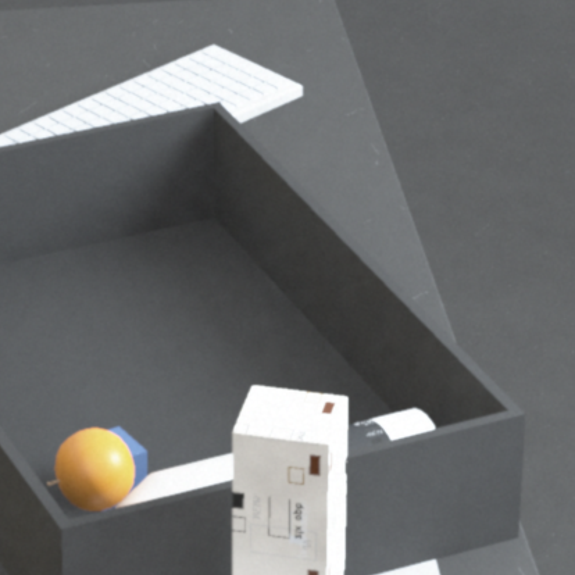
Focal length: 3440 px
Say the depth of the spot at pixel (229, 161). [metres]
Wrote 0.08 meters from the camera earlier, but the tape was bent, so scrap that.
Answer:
3.21 meters
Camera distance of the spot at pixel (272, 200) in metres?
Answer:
3.13 meters
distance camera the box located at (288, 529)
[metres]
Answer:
2.59 meters
